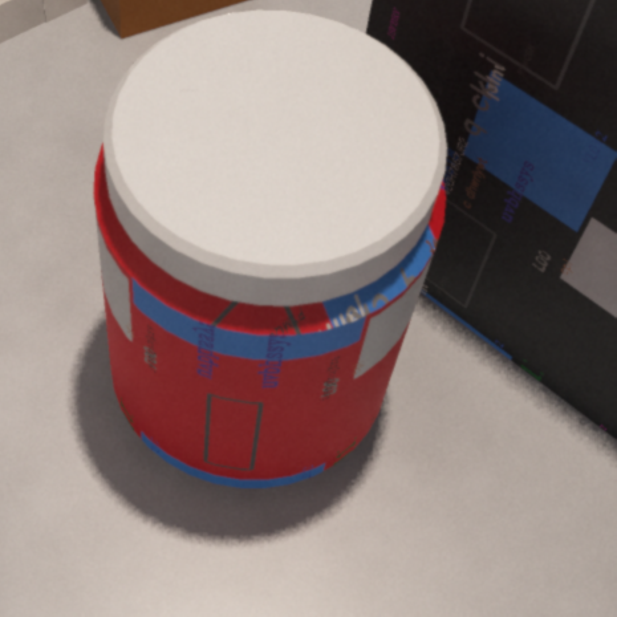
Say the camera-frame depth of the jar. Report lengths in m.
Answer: 0.24 meters
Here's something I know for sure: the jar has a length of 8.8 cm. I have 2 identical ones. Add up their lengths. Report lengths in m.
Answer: 0.176 meters
